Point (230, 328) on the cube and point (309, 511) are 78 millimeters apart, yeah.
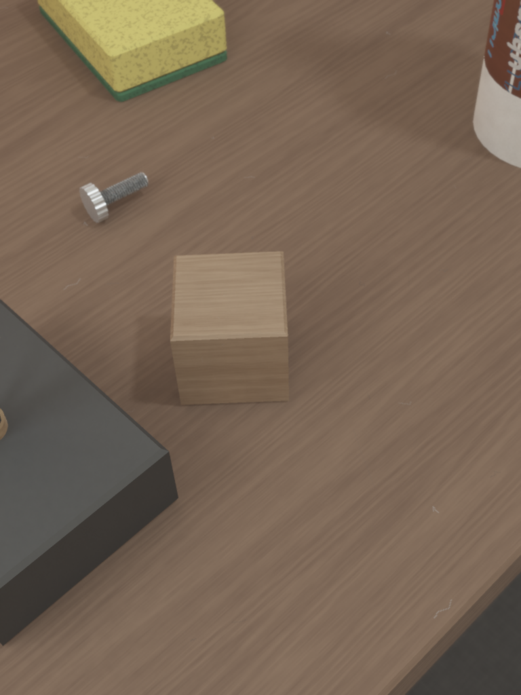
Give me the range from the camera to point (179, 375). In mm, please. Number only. 391
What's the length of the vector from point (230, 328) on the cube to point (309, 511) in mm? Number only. 78
